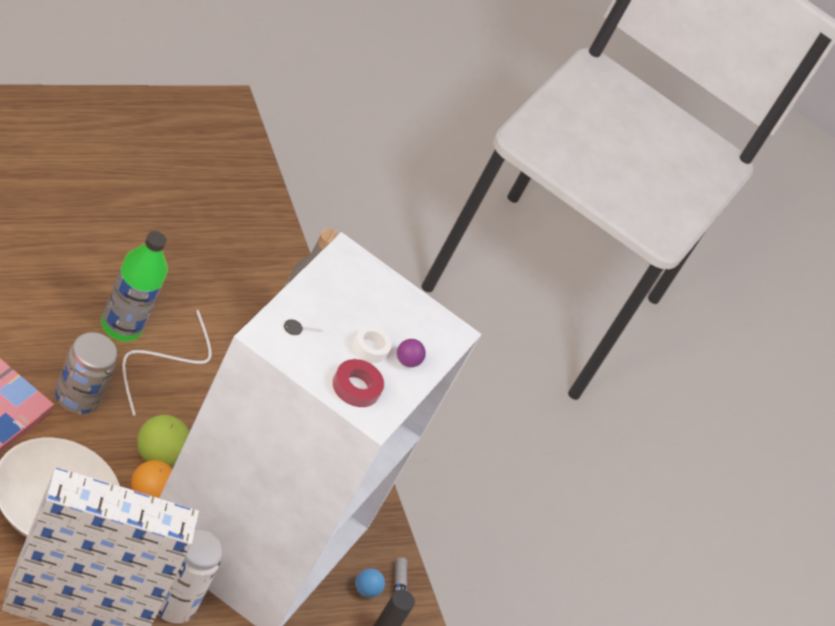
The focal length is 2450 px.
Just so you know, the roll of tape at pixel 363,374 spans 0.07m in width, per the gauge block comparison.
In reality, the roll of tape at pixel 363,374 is 0.07m wide.
